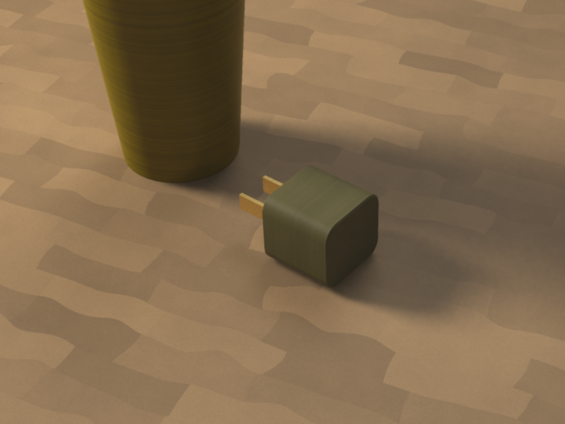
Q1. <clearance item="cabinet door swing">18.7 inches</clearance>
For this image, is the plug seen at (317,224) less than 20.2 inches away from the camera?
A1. yes

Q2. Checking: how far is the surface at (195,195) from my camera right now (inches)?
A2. 17.9

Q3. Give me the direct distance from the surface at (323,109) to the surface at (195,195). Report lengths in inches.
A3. 2.9

